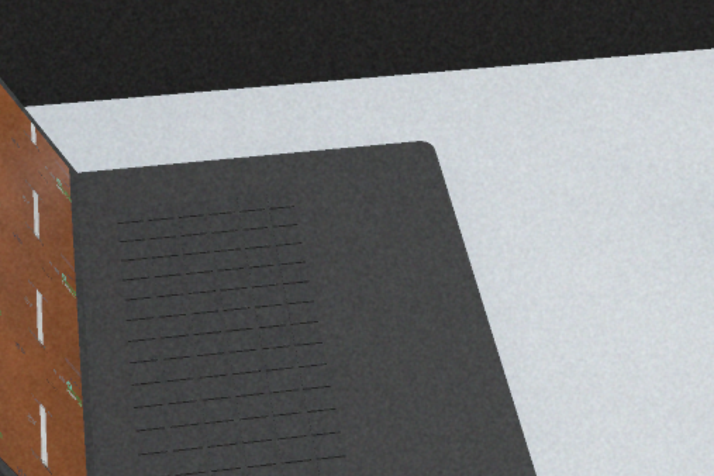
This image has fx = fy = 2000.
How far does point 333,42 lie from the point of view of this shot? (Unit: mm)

1633 millimetres

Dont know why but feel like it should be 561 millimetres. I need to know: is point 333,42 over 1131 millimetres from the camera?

yes

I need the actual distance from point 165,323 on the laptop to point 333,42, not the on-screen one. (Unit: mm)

512 millimetres

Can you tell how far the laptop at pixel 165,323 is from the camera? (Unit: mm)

1175 millimetres

